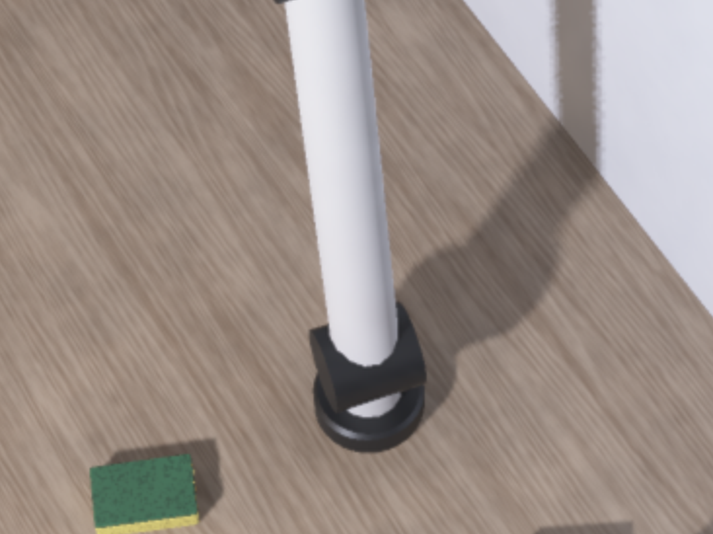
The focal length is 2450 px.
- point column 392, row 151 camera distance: 2.44 meters
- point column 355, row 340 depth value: 2.15 meters
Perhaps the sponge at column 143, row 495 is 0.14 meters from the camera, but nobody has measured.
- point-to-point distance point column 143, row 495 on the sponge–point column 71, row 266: 0.27 meters
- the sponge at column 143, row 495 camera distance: 2.22 meters
